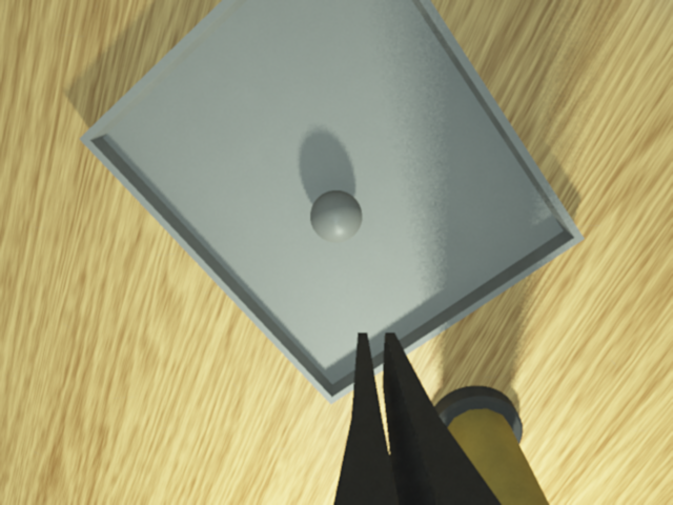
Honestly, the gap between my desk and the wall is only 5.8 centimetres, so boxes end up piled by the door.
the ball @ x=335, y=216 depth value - 34.7 centimetres
